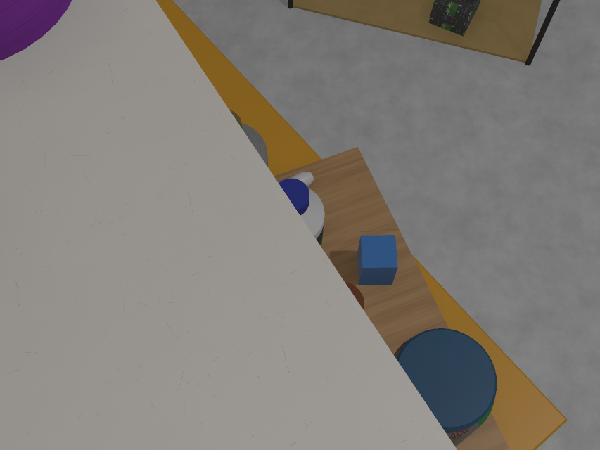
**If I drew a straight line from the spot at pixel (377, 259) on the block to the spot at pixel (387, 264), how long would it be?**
Approximately 1 cm.

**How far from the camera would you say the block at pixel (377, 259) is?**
Approximately 70.3 cm.

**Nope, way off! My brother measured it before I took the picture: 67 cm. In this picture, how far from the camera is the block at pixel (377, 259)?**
67 cm.

